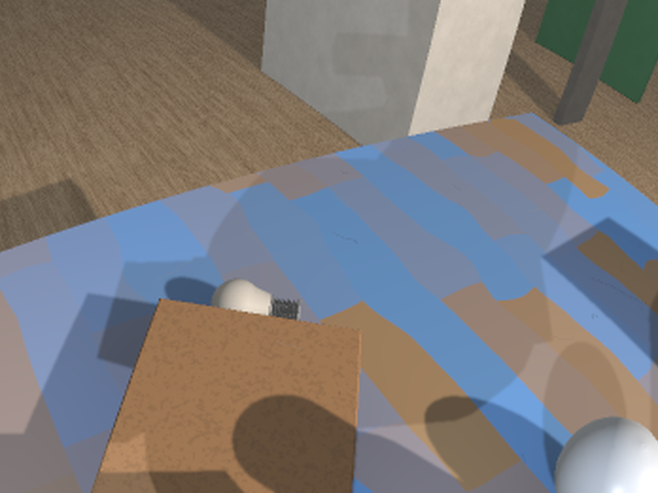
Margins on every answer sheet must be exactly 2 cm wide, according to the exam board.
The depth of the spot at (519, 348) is 24 cm.
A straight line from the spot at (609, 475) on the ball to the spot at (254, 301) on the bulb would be 14 cm long.
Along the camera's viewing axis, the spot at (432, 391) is 21 cm out.
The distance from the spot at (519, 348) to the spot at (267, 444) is 14 cm.
